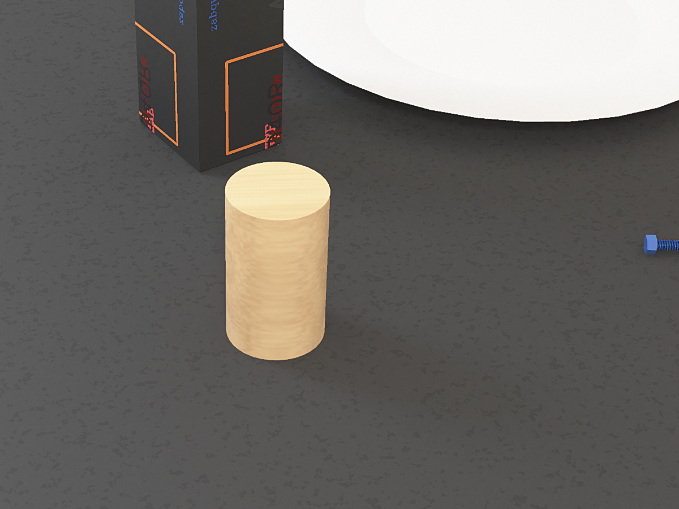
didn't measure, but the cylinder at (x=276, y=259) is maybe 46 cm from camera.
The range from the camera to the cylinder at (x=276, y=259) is 49.8 cm.
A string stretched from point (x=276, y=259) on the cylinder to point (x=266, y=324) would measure 2.7 cm.
